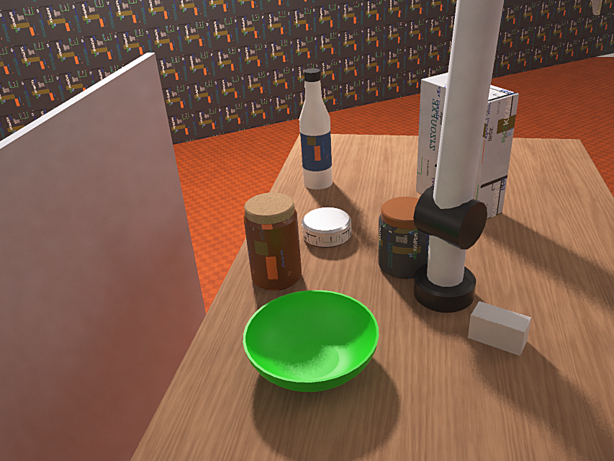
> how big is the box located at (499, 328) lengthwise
About 0.072 m.
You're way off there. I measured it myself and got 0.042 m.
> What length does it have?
0.042 m.
